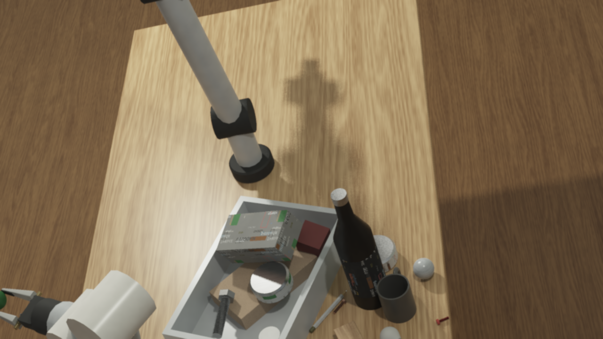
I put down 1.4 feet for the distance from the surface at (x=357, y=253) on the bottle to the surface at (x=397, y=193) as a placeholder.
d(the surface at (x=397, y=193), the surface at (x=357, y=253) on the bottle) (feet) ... 1.2
